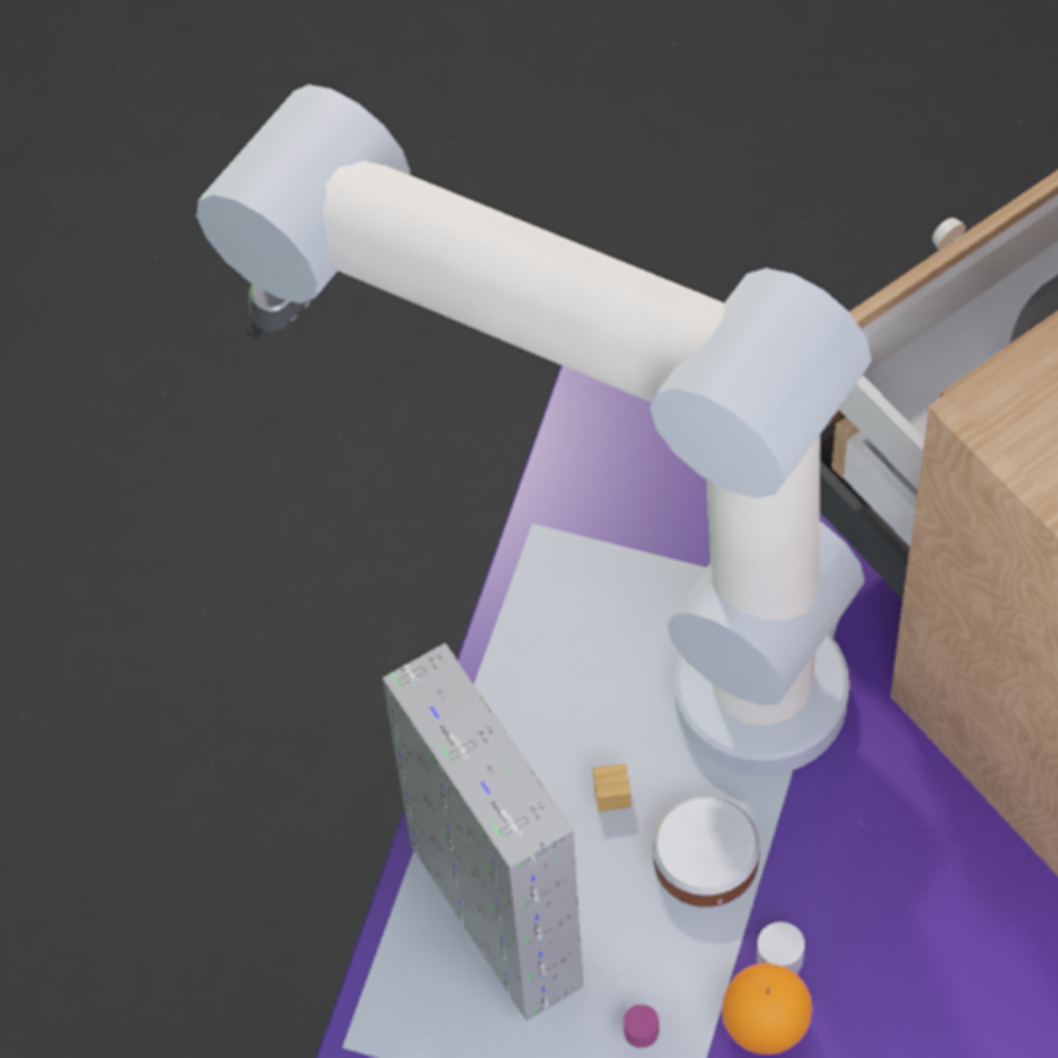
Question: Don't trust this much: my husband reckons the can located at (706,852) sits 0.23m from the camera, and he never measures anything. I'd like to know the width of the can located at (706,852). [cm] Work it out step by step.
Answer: Distance from the camera ≈ 252.1 cm
Opposite edges: (653, 852), (759, 852)
Size in pixels = 759 - 653 = 106 px
Focal length ≈ 3190 px
Real size = distance from the camera * size in pixels / focal length = 252.1 * 106 / 3190 = 8.4 cm
